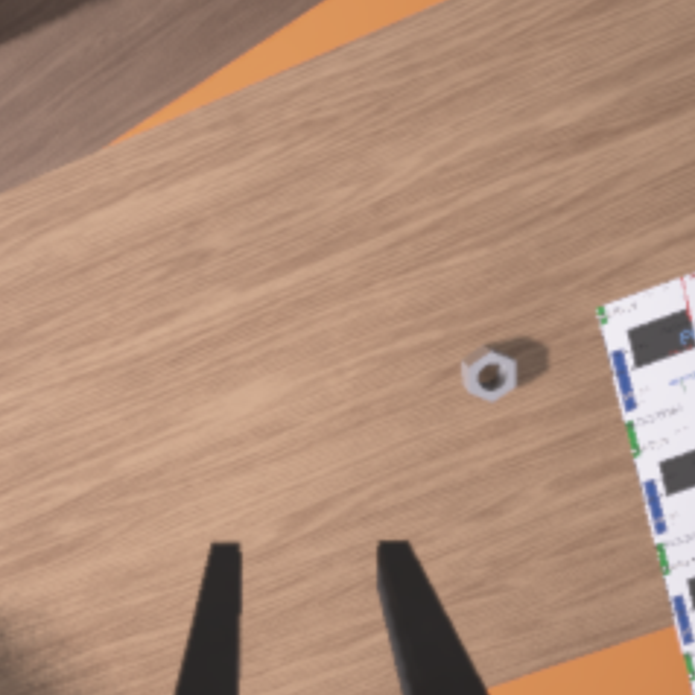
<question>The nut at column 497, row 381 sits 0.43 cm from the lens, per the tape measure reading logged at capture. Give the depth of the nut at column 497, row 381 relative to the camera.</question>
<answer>About 0.433 metres, going by the photo. Is 0.43 cm a typo?</answer>
